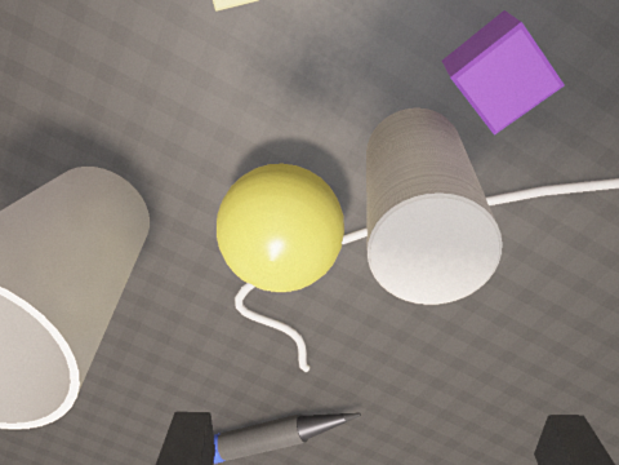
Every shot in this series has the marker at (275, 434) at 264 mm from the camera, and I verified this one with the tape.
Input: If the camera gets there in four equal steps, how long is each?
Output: That would be 66 mm.
